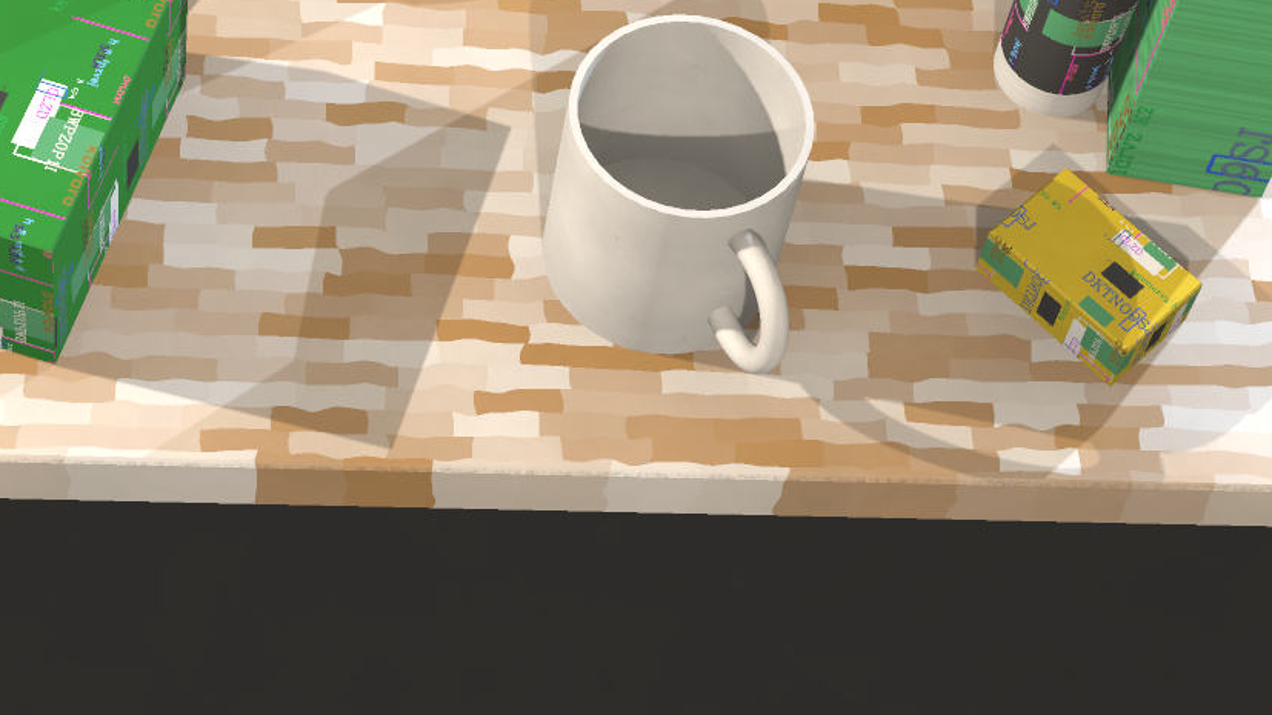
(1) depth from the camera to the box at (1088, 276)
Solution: ~1.23 metres
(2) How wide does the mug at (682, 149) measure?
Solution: ~0.08 metres
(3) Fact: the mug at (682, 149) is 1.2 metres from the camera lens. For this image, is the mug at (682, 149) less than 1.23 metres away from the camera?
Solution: yes
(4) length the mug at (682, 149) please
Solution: ~0.12 metres
